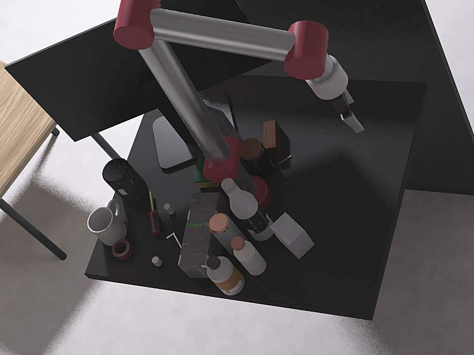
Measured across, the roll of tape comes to 0.05 m.
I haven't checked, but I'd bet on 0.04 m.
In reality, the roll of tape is 0.05 m wide.
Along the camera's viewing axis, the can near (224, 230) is 2.47 m out.
